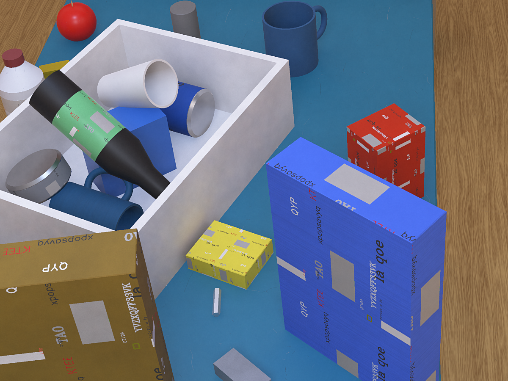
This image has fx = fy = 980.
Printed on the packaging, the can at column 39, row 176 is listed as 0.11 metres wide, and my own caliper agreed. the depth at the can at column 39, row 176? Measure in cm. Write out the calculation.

Actual size = 11.0 cm (from the question)
Opposite edges: (12, 194), (65, 159)
Size in pixels = sqrt((65 - 12)^2 + (194 - 159)^2) = 64 px
Depth = focal length * actual size / size in pixels = 980 * 11.0 / 64 = 168.4 cm
